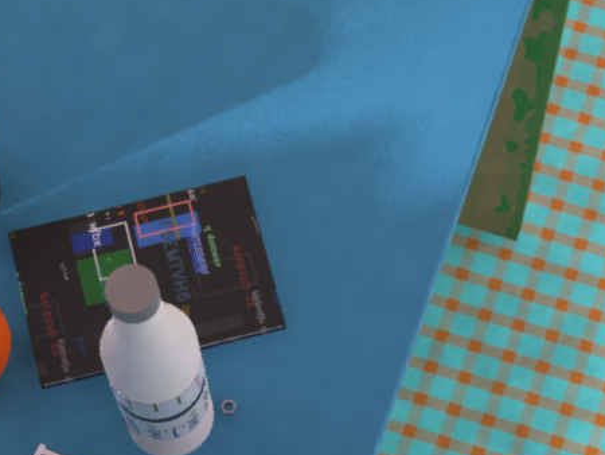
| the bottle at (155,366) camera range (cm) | 106.6 |
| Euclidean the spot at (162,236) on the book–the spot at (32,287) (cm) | 9.7 |
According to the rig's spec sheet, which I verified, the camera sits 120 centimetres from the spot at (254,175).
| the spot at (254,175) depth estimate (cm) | 120 |
